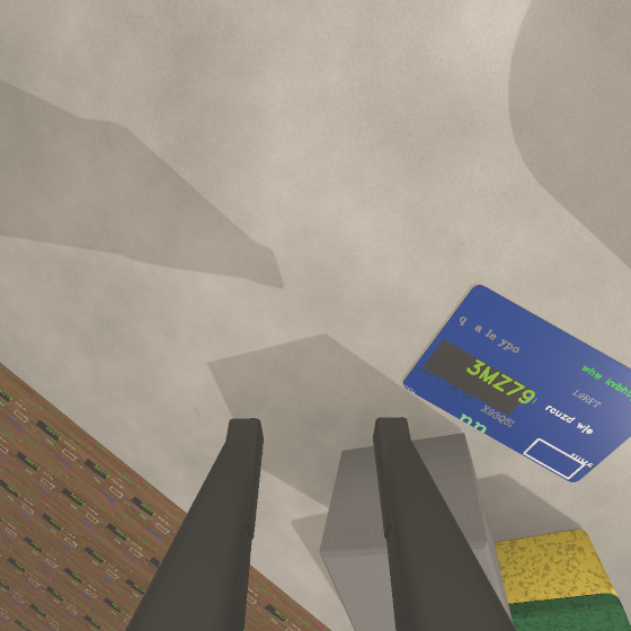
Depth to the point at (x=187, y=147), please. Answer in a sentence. The camera is separated from the point at (x=187, y=147) by 15.4 cm.
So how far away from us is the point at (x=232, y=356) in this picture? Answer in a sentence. The point at (x=232, y=356) is at a depth of 18.5 cm.
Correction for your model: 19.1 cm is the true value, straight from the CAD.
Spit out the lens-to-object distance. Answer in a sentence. The point at (x=232, y=356) has a depth from the camera of 19.1 cm.
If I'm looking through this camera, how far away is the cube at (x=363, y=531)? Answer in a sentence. The camera depth at the cube at (x=363, y=531) is 14.6 cm.
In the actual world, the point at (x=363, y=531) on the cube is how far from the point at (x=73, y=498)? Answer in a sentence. Measured point to point, the point at (x=363, y=531) on the cube and the point at (x=73, y=498) are 152.5 cm apart.
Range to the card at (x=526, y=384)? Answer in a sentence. The distance from the camera to the card at (x=526, y=384) is 16.4 cm.
